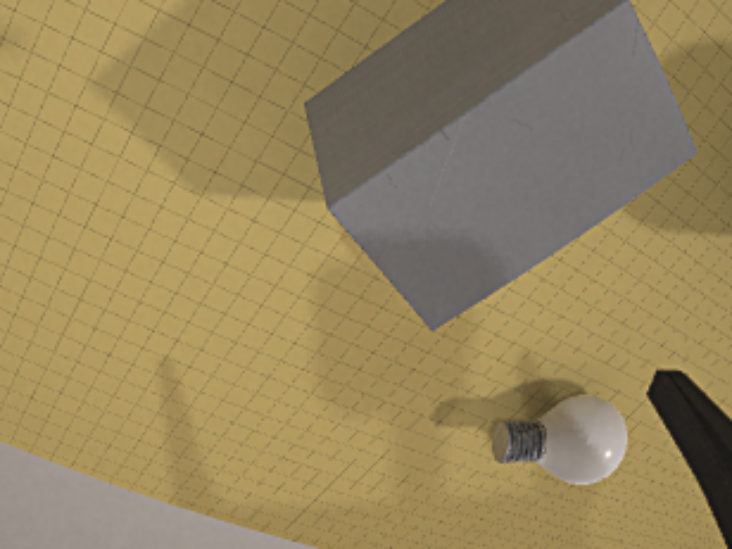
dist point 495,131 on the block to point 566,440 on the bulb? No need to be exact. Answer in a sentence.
The vector from point 495,131 on the block to point 566,440 on the bulb has a length of 16 centimeters.
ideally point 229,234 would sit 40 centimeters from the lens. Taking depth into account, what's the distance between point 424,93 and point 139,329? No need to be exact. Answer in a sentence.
The straight-line distance between point 424,93 and point 139,329 is 14 centimeters.
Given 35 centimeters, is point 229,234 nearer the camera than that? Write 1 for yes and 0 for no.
1
